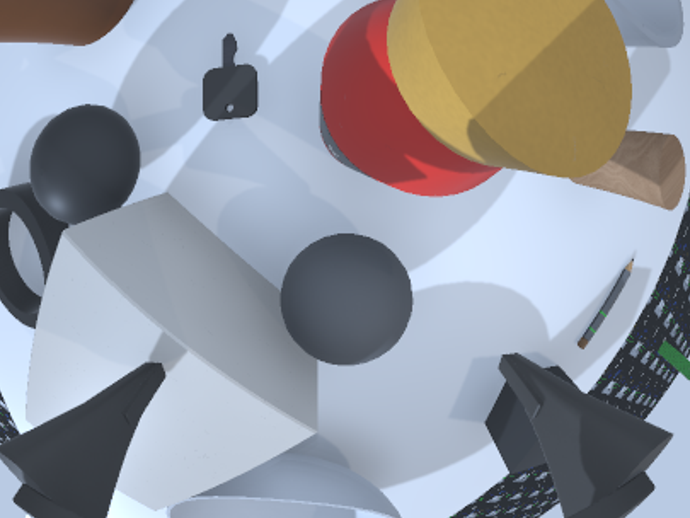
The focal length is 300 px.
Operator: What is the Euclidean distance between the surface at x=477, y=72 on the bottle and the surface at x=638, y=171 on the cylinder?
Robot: roughly 144 mm
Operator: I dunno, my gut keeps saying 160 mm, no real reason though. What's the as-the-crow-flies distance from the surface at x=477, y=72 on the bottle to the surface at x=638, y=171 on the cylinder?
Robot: roughly 144 mm
